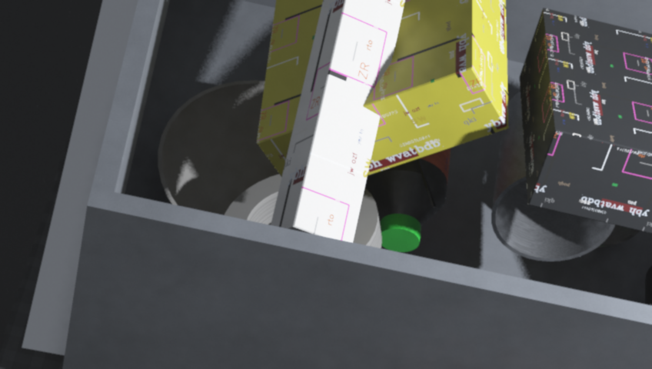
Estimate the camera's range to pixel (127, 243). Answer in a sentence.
Pixel (127, 243) is at a depth of 1020 millimeters.

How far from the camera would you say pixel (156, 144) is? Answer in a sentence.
Seen from the camera, pixel (156, 144) lies at a depth of 1300 millimeters.

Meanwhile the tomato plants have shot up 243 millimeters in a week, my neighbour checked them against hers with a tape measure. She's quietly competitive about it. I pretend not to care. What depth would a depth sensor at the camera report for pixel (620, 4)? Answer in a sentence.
The distance between the lens and pixel (620, 4) is 1357 millimeters.

